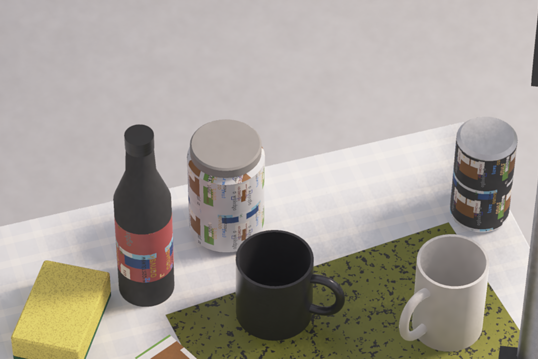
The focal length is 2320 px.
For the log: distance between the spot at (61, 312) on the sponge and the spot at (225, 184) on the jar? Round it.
About 22 cm.
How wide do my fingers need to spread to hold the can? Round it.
Approximately 6 cm.
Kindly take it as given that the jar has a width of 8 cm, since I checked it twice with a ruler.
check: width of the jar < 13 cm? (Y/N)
Y
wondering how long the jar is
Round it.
It's 15 cm long.
